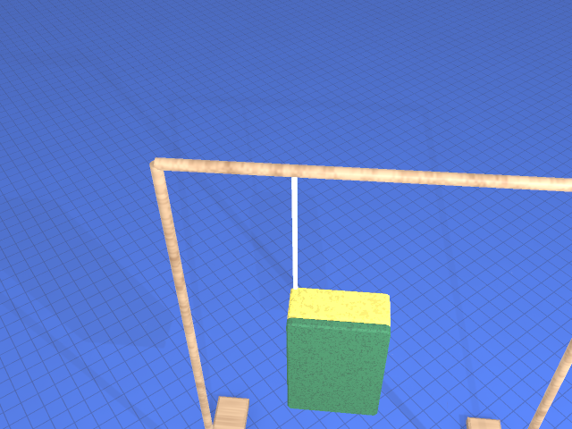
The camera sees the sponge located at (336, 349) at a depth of 14 inches.
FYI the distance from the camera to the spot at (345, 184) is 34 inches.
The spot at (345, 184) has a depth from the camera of 34 inches.
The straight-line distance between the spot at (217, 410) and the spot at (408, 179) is 15 inches.
